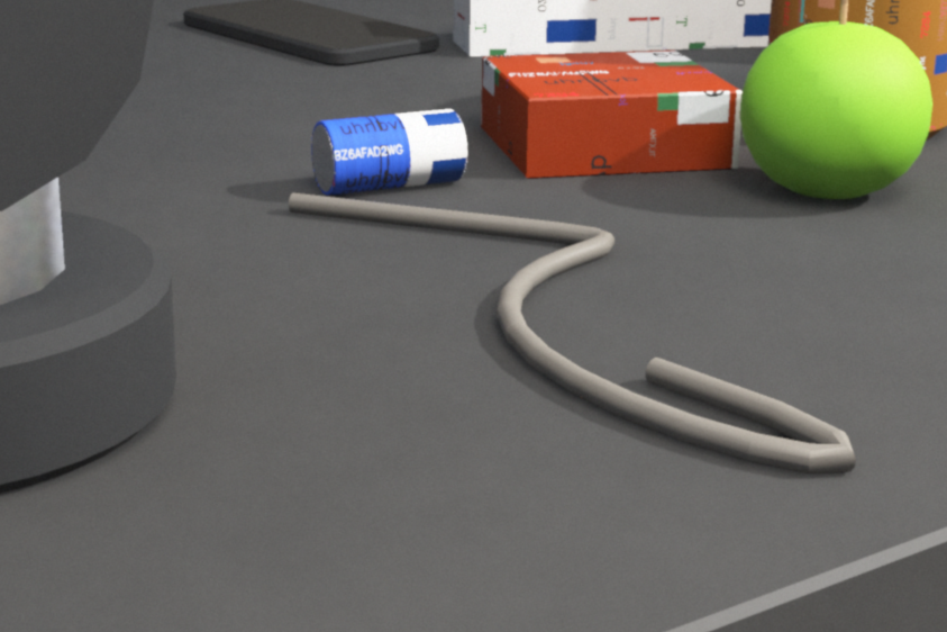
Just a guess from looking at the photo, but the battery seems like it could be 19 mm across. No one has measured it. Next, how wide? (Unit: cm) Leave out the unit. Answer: 2.5
